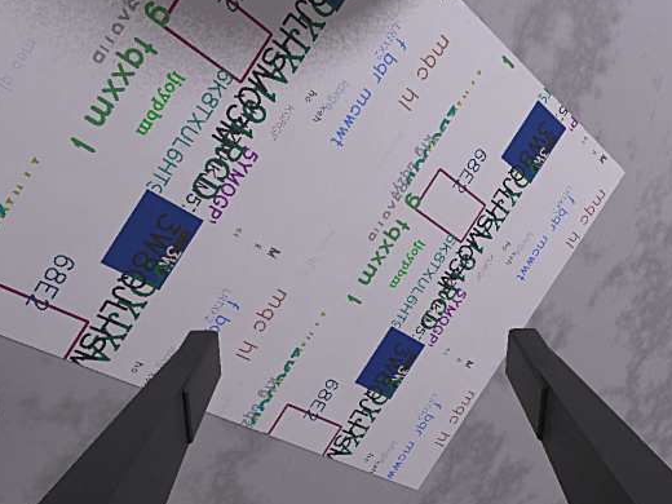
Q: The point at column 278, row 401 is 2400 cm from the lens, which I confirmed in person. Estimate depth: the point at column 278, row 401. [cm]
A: I think there's been a mix-up: it looks like 28.2 cm, not 2400 cm.
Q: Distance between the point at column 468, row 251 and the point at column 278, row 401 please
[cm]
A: I'd say 11.7 cm.
